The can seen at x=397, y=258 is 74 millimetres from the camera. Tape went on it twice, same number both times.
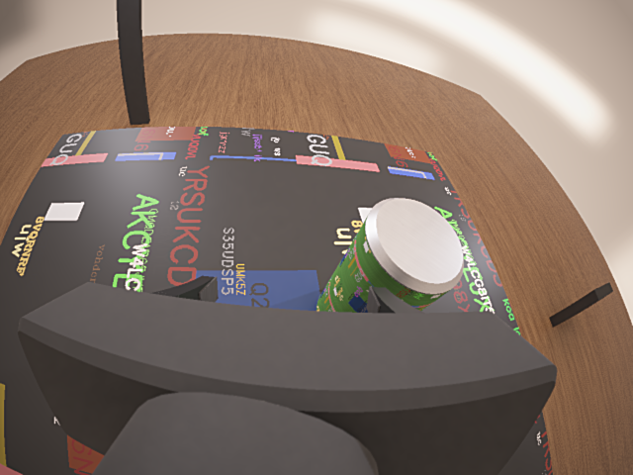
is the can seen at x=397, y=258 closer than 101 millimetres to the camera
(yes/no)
Yes.
